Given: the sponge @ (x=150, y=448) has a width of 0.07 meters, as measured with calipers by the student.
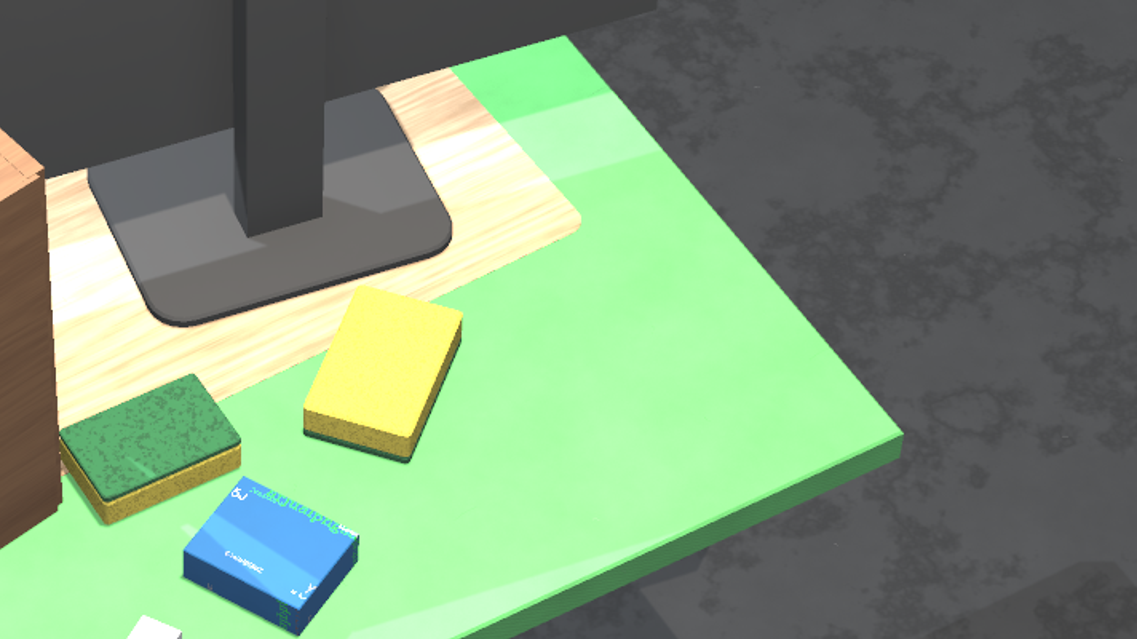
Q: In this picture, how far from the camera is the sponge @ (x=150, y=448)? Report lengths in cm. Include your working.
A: Physical size = 7.0 cm (as stated)
Endpoints: (130, 400), (171, 495)
Size in the image = sqrt((171 - 130)^2 + (495 - 400)^2) = 103 px
Focal length ≈ 4200 px
Distance = focal length * physical size / size in the image = 4200 * 7.0 / 103 = 285.4 cm
